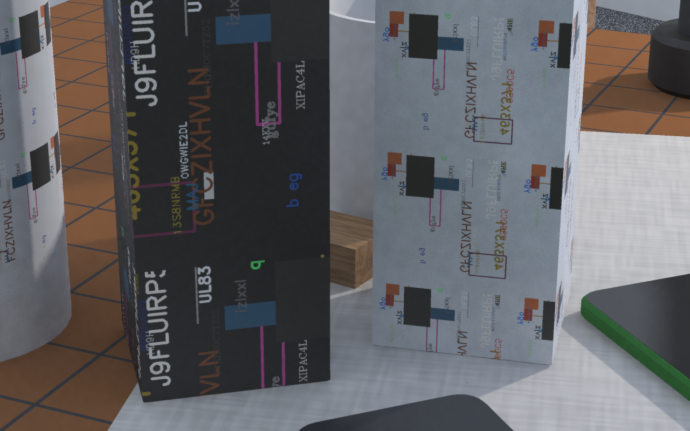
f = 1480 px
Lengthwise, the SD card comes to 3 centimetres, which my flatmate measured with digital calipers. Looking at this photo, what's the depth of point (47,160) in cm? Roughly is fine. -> 56 centimetres
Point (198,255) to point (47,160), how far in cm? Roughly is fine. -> 8 centimetres
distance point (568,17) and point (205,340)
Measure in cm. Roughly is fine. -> 17 centimetres
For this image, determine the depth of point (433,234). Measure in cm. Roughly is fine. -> 55 centimetres
